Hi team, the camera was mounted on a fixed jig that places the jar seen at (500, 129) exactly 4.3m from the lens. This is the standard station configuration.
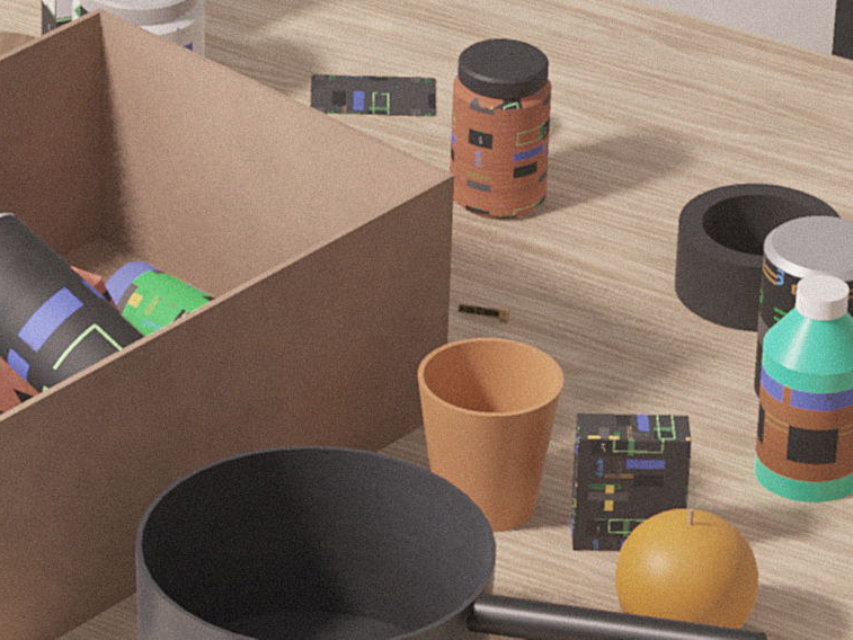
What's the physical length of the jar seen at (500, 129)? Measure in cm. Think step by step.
Depth = 430.0 cm (from the question)
Edge pixels: (495, 218), (505, 38)
Apparent span = √((505 - 495)² + (218 - 38)²) = 180 px
Focal length ≈ 5120 px
Real span = depth · apparent span / focal length = 430.0 · 180 / 5120 = 15.1 cm
